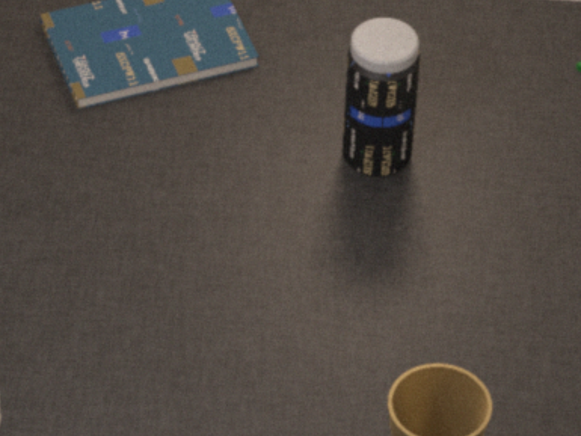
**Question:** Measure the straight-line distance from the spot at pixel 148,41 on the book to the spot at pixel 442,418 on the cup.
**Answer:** 0.6 m

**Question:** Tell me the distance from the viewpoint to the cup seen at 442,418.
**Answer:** 2.2 m

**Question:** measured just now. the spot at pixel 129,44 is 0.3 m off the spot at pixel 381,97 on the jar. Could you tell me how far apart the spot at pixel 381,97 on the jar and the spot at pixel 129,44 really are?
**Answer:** 0.3 m

